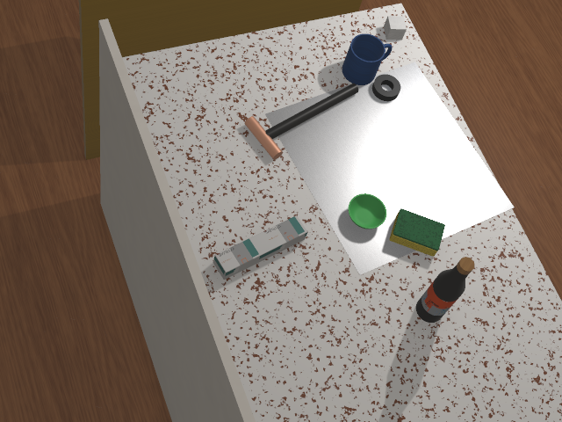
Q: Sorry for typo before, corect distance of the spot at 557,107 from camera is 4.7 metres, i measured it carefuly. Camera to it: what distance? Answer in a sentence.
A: That's 4.7 metres.
